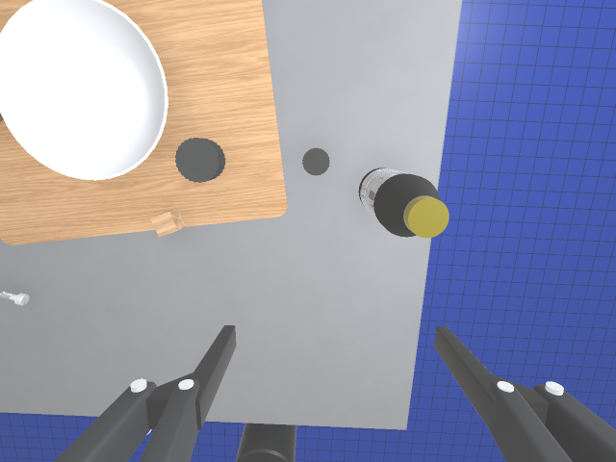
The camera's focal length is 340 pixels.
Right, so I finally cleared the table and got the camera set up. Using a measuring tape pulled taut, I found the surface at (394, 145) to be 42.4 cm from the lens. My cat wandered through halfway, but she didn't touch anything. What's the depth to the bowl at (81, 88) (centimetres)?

About 40.7 cm

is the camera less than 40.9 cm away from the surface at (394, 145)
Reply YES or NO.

NO

